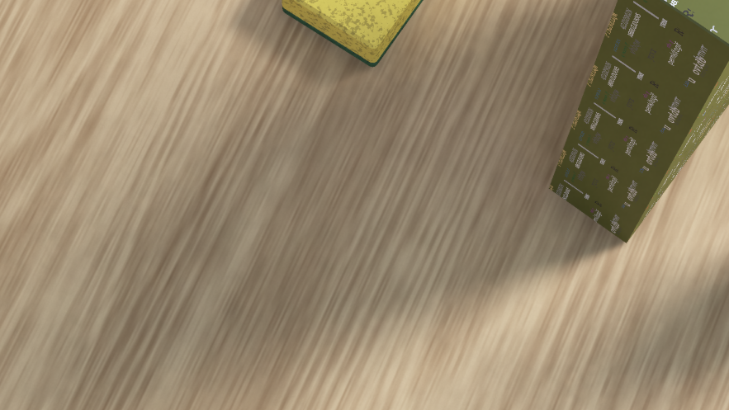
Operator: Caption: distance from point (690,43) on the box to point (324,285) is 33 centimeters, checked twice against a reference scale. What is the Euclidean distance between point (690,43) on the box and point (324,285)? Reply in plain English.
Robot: Straight-line distance, point (690,43) on the box to point (324,285): 33 centimeters.
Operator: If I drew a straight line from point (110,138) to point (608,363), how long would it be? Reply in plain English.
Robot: In the real scene, point (110,138) and point (608,363) are separated by 31.9 centimeters, point to point.
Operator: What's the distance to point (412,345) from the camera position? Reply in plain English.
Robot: Relative to the camera, point (412,345) sits at a depth of 103.2 centimeters.
